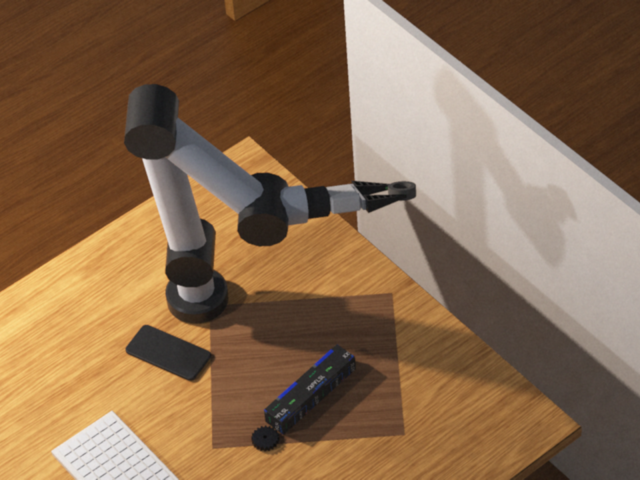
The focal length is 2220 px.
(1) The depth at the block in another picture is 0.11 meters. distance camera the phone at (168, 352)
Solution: ~3.95 meters.
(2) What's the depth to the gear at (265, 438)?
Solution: ~3.83 meters.
